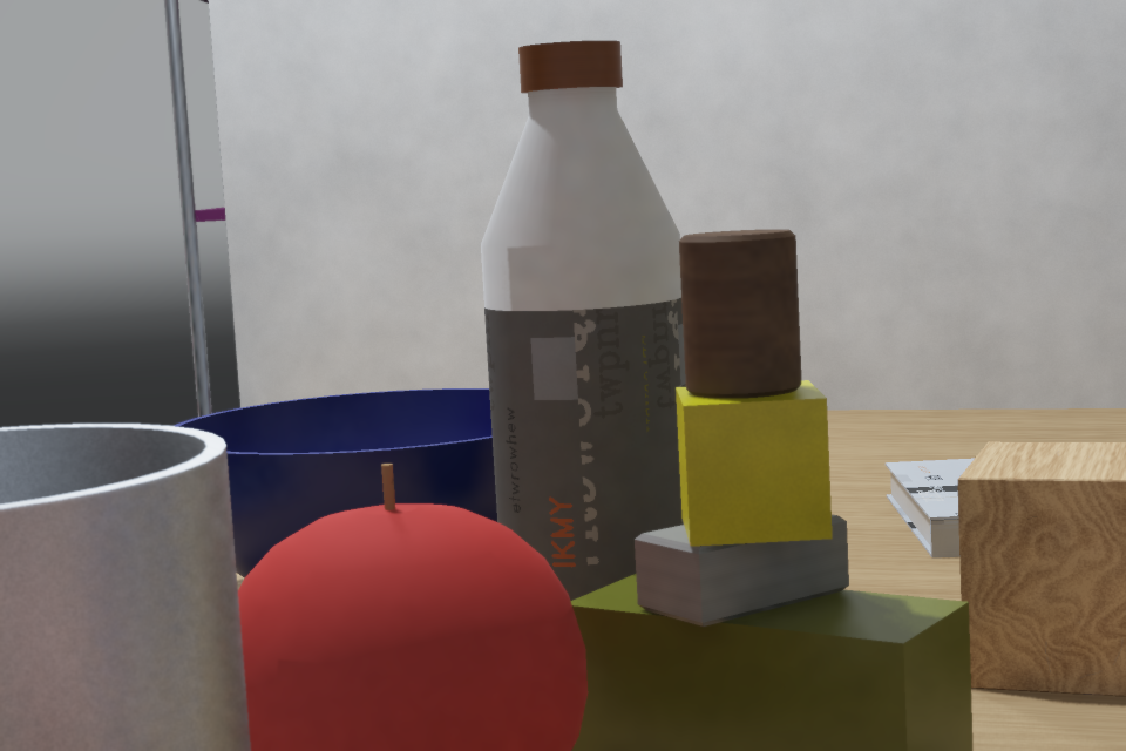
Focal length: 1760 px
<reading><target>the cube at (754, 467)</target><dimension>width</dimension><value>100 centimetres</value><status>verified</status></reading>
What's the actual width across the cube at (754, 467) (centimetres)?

That 100 centimetres doesn't fit this picture. I'd estimate 3.5 centimetres.

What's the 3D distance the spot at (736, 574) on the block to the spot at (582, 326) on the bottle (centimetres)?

roughly 9.9 centimetres

